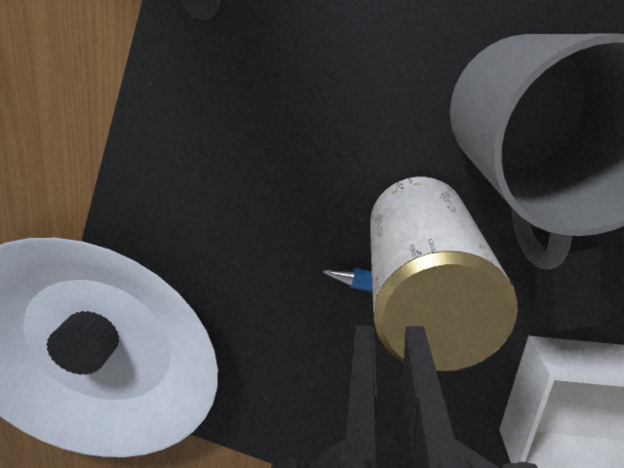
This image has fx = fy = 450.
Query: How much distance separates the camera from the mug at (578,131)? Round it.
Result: 11 inches
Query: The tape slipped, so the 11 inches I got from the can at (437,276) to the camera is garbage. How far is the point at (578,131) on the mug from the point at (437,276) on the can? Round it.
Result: 6 inches
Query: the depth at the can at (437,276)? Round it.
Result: 8 inches
